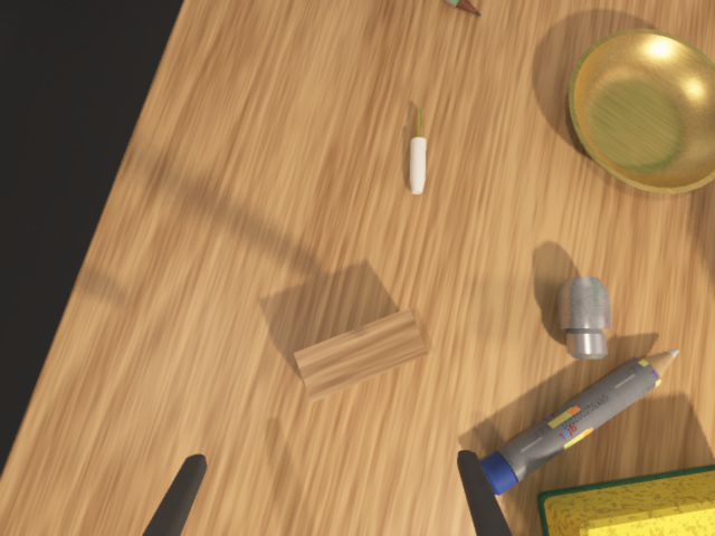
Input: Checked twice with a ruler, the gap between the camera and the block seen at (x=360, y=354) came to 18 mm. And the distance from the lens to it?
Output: 18 mm can't be right. It looks like about 18.2 cm.
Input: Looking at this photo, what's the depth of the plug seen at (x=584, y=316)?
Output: Close to 19.5 cm.
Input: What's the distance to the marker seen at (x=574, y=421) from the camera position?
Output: Its depth is about 19.3 cm.
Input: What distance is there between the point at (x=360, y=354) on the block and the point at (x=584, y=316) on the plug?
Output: Looks like 10.6 cm.
